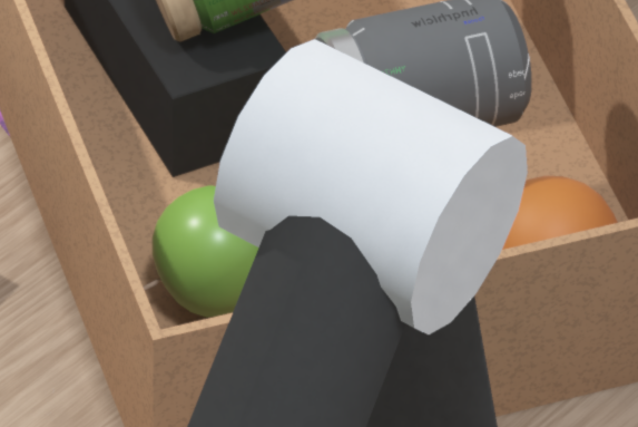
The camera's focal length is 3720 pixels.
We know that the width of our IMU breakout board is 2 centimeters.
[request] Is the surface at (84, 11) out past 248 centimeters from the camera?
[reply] nope
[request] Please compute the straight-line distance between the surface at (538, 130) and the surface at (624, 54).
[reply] About 11 centimeters.
